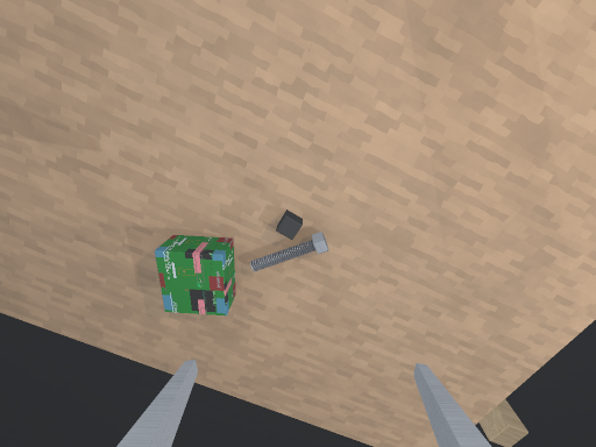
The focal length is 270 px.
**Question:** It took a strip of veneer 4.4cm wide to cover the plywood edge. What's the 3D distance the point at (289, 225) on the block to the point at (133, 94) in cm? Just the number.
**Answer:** 22.6

